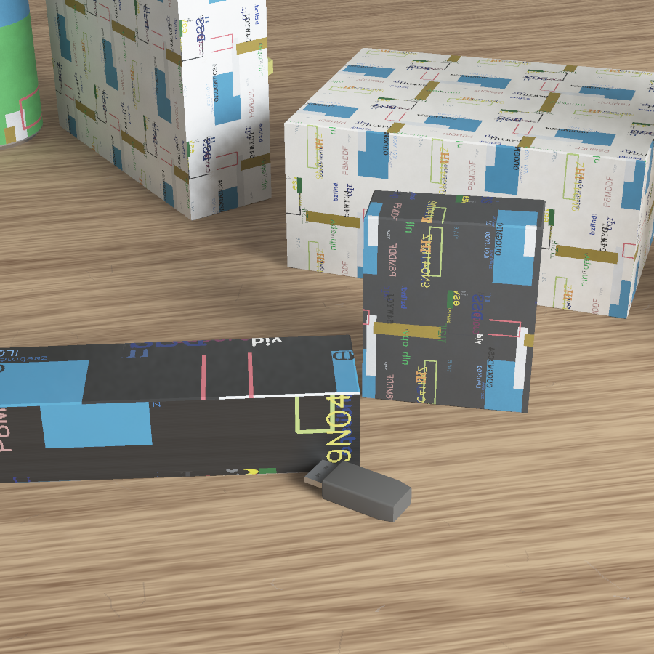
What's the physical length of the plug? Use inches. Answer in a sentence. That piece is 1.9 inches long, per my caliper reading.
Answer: I'll go with the given 1.9 inches.
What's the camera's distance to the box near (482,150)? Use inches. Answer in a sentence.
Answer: The camera is 28.3 inches from the box near (482,150).
